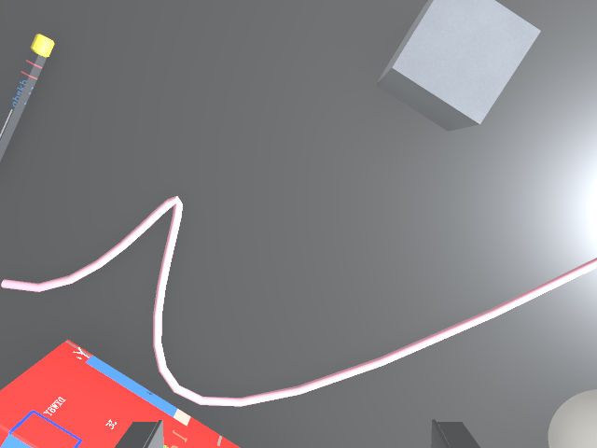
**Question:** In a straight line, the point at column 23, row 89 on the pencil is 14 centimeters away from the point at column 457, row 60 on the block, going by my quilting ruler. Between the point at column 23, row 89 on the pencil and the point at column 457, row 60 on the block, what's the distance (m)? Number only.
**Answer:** 0.14

